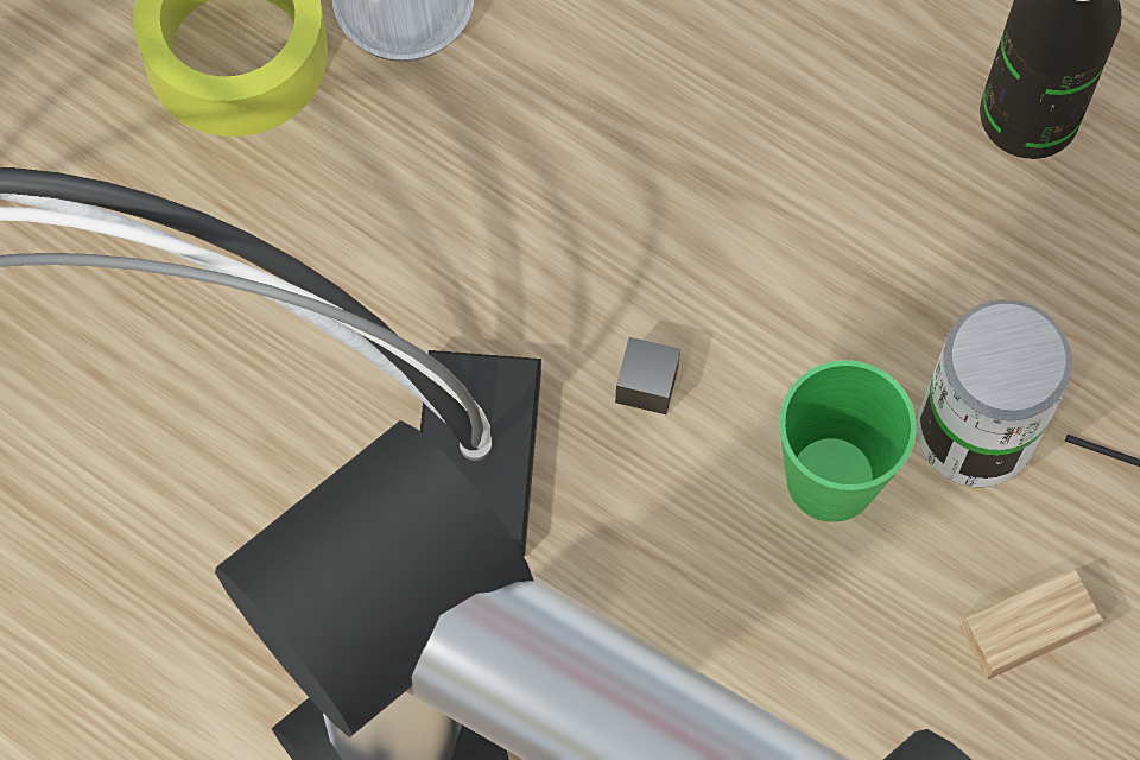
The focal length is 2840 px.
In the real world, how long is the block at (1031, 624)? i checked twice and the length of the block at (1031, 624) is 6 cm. 6 cm
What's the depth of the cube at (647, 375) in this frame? 132 cm
